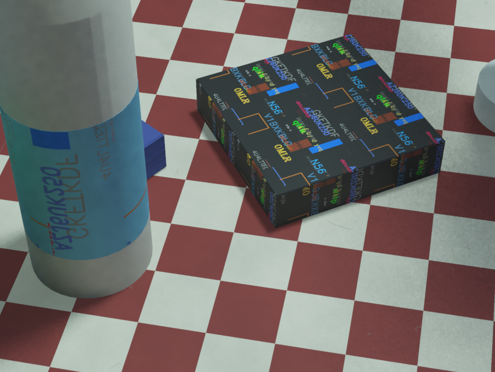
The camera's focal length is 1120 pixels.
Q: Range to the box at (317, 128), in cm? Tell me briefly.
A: Roughly 85 cm from the viewpoint.
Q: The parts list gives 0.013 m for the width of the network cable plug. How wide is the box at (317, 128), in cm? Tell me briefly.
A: roughly 14.7 cm
